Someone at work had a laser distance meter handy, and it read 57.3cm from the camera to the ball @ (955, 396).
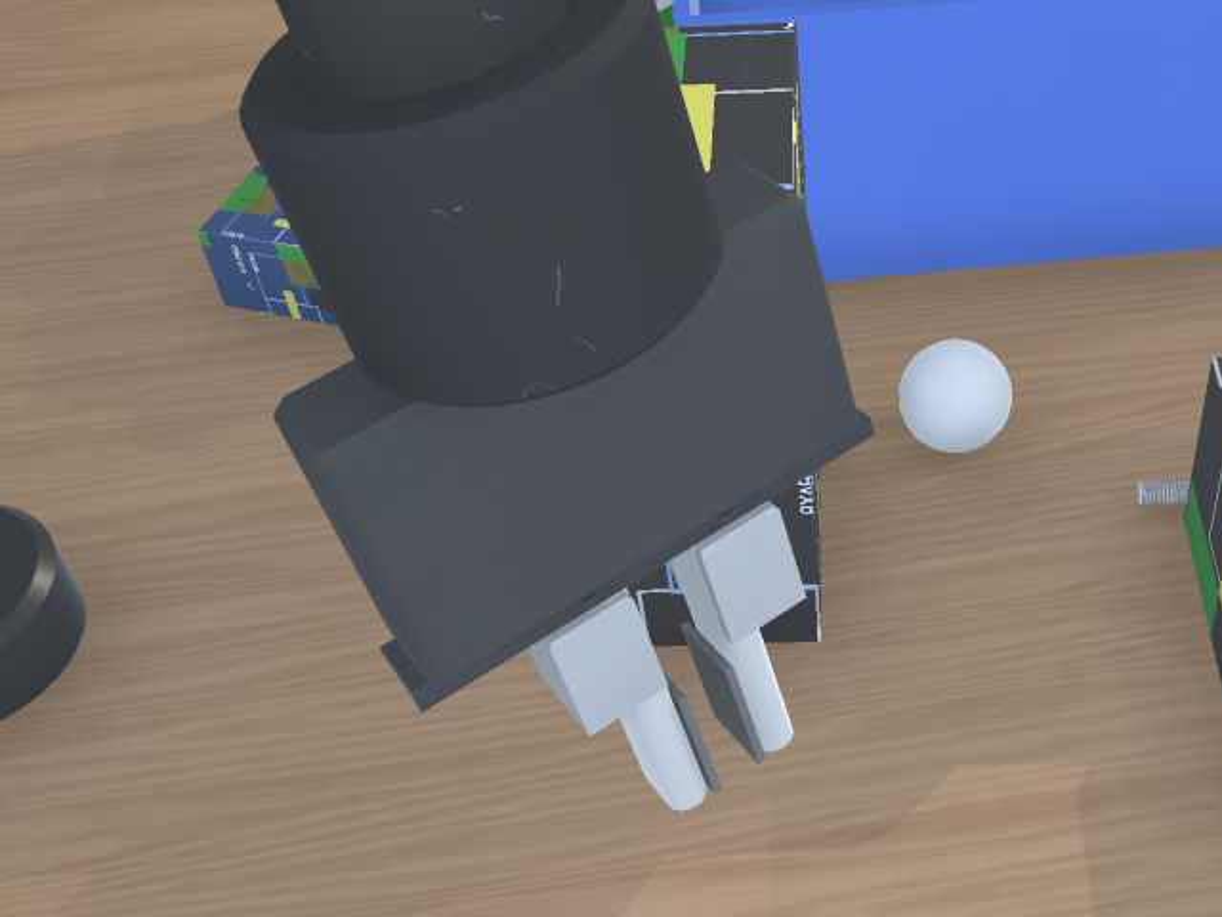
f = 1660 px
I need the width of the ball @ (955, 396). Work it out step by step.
Depth ≈ 57.3 cm (as stated)
Edges: (900, 396), (1011, 396)
Apparent size = 1011 - 900 = 111 px
Physical size = depth × apparent size / focal length = 57.3 × 111 / 1660 = 3.8 cm
